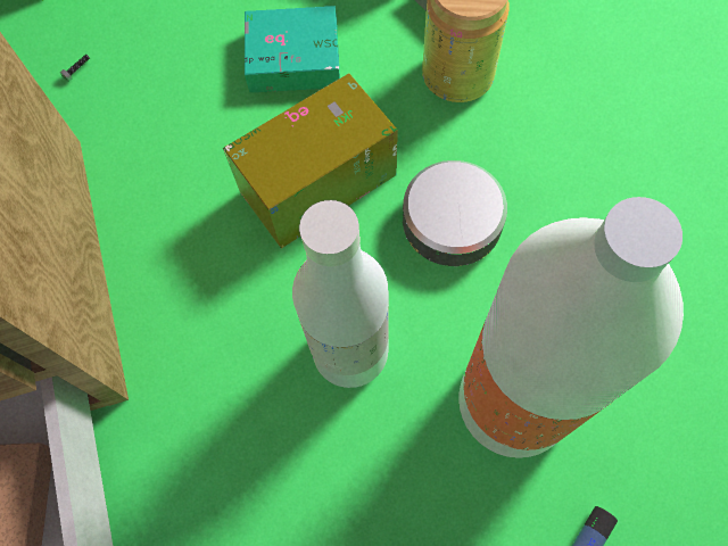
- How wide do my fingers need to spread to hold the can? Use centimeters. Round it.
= 8
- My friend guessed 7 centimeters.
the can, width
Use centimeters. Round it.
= 8
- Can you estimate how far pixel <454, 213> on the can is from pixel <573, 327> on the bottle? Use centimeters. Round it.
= 28
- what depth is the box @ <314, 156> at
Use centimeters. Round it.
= 57
